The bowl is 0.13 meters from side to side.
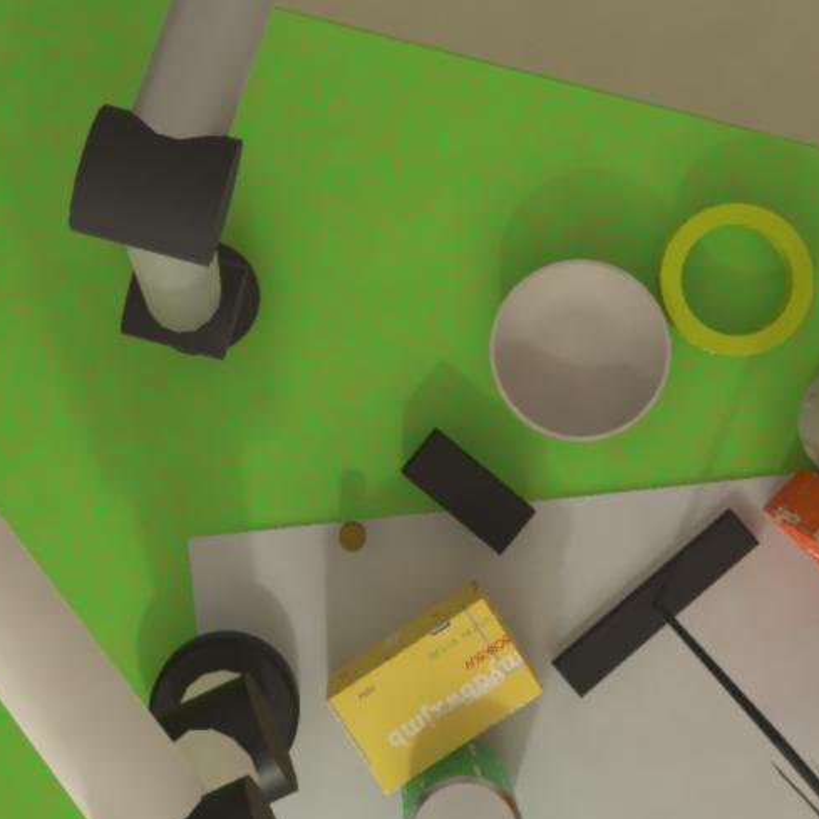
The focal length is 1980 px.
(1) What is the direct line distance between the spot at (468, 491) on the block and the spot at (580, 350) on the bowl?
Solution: Straight line: 0.13 meters.
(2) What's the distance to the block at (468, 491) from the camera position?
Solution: The depth is 1.42 meters.
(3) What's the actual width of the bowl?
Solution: 0.13 meters, as you mentioned.
